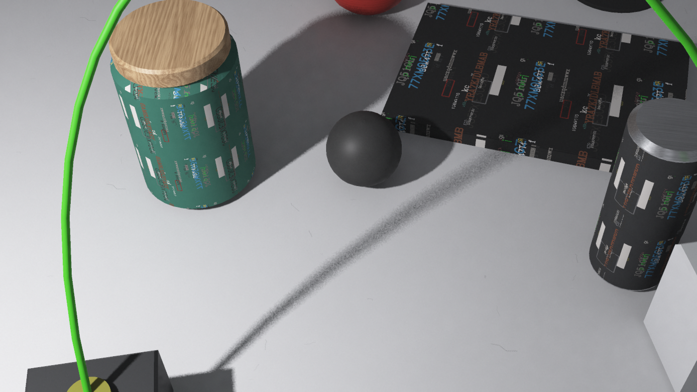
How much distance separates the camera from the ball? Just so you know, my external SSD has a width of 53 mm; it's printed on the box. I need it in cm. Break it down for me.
Real size: about 5.5 cm
Edge pixels: (326, 148), (401, 148)
Size in pixels = 401 - 326 = 75 px
Focal length: about 850 px
Depth = focal length * real size / size in pixels = 850 * 5.5 / 75 = 62.3 cm
